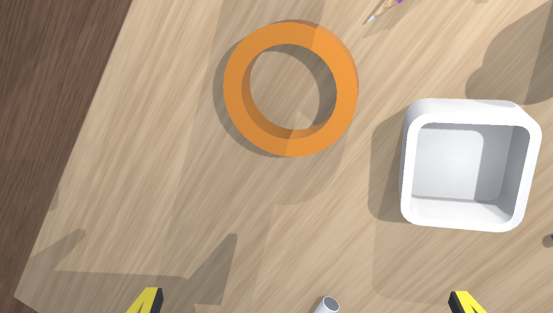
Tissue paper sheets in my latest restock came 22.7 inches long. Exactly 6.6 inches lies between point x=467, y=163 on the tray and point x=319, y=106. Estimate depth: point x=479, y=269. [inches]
approximately 19.3 inches
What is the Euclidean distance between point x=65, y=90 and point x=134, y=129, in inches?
approximately 55.7 inches
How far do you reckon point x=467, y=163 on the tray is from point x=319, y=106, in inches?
6.6 inches
